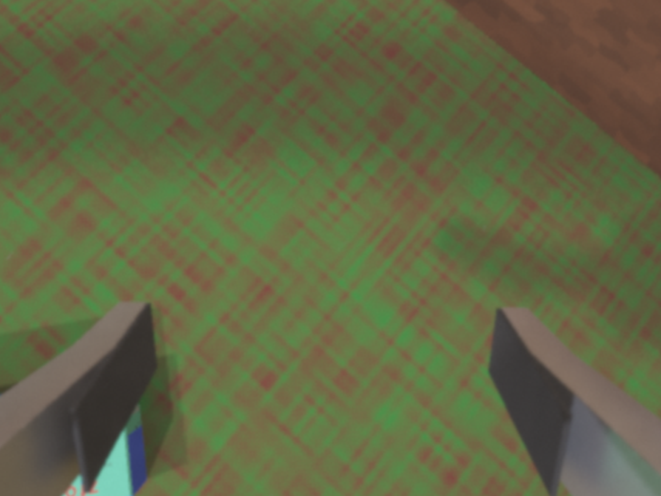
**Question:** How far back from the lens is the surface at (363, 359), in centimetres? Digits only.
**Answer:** 24.8

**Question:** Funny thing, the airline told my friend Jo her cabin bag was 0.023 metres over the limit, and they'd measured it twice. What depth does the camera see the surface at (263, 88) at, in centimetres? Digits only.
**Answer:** 26.1

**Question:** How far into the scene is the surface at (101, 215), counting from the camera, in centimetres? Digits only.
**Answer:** 24.5

